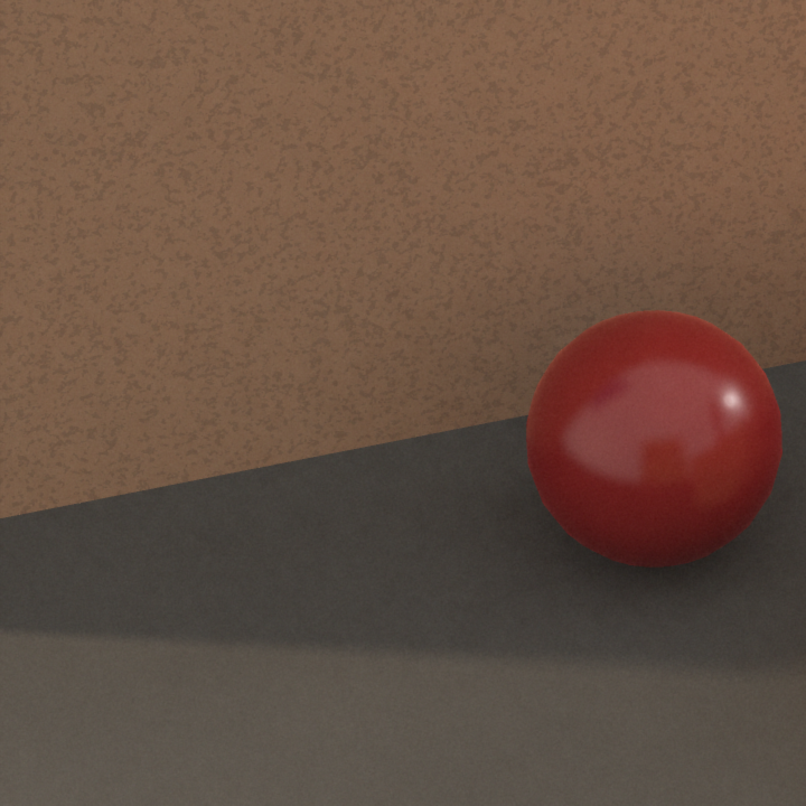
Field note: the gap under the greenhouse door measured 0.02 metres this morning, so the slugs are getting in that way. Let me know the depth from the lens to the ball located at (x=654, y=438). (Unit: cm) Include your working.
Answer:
Real span ≈ 4.2 cm
Edges: (547, 367), (759, 509)
Apparent span = sqrt((759 - 547)^2 + (509 - 367)^2) = 255 px
Focal length ≈ 4910 px
Distance from the camera = focal length * real span / apparent span = 4910 * 4.2 / 255 = 80.9 cm
